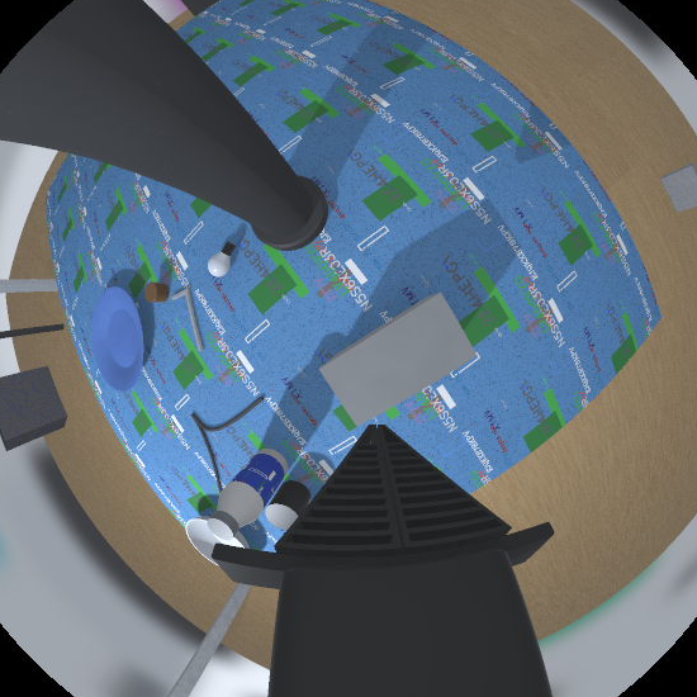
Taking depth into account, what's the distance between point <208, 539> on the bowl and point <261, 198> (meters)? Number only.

0.539

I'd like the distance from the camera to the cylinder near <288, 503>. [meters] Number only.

0.289

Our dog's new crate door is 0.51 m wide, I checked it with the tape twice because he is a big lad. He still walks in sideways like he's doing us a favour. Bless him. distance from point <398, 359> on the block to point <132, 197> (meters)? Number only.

0.505

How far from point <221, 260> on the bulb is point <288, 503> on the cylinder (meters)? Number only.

0.299

